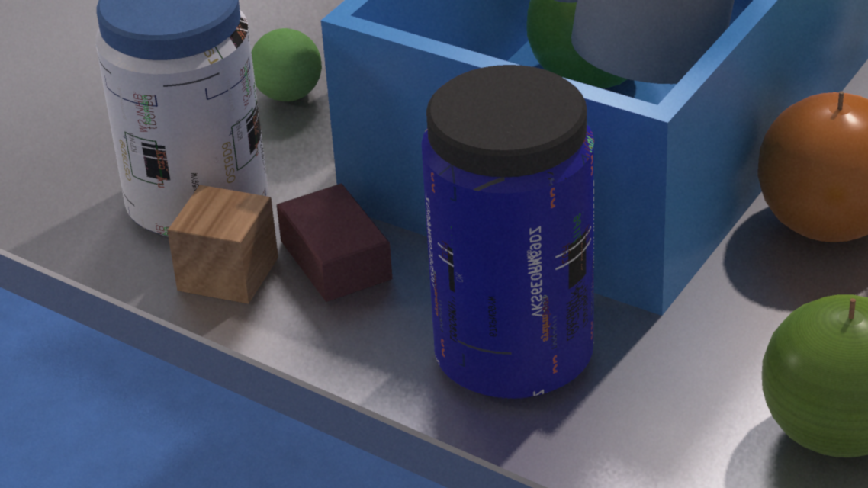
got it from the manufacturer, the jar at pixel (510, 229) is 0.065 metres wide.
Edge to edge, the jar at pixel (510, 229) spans 0.065 metres.
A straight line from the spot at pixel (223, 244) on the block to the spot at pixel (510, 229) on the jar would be 0.155 metres long.
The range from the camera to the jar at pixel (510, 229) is 0.785 metres.
